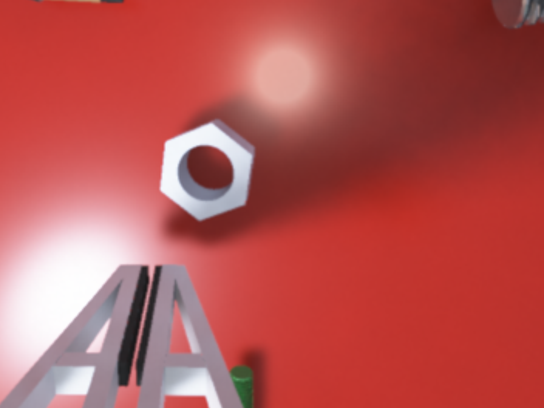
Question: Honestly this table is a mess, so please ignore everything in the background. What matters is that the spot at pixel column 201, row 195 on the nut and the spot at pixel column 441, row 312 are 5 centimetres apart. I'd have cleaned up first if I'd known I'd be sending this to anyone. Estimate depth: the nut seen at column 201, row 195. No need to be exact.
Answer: 9 centimetres

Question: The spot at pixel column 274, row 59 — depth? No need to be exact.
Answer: 8 centimetres

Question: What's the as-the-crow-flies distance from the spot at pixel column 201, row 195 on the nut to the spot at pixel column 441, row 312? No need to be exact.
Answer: 5 centimetres

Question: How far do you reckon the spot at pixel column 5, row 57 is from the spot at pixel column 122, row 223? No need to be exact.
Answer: 4 centimetres

